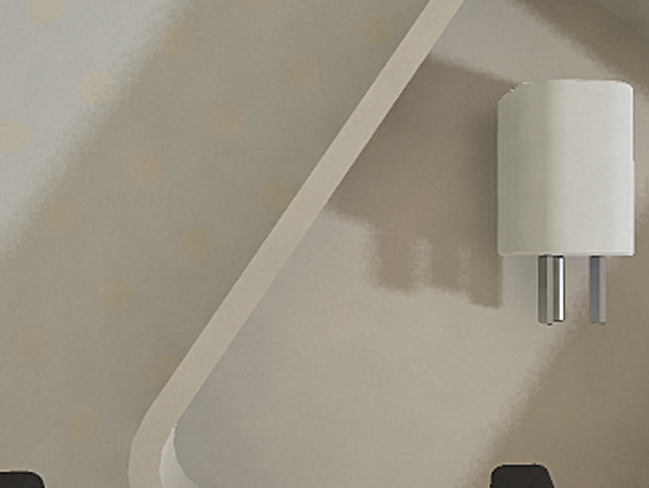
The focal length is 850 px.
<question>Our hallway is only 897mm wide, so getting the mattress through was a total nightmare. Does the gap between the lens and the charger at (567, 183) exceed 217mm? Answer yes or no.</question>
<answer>No</answer>
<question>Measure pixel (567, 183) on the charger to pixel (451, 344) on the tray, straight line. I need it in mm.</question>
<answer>53mm</answer>
